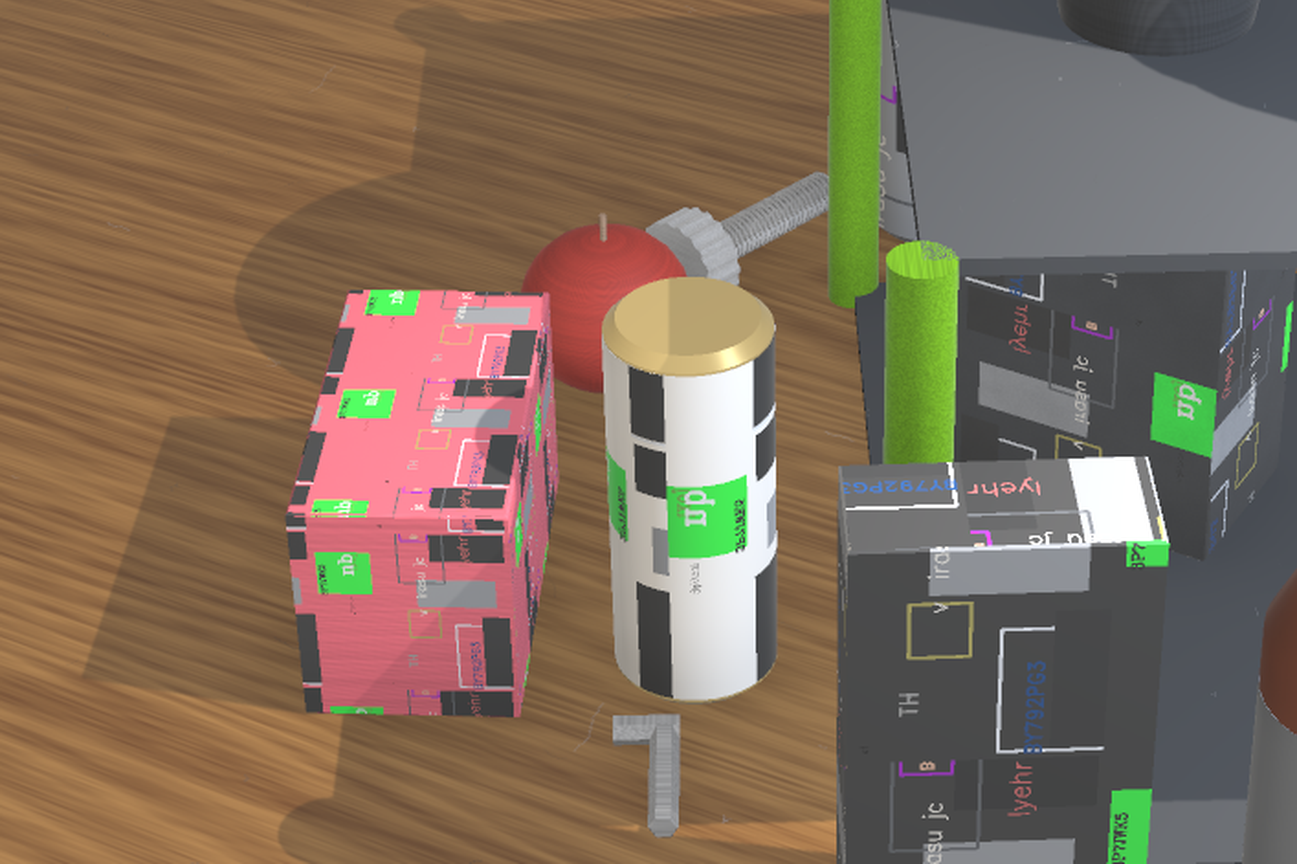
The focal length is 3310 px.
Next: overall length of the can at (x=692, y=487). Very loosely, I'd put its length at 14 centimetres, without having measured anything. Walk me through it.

Distance ≈ 104.0 cm
Edge pixels: (688, 277), (691, 703)
Span in pixels = sqrt((691 - 688)^2 + (703 - 277)^2) = 426 px
True span = distance * span in pixels / focal length = 104.0 * 426 / 3310 = 13.4 cm
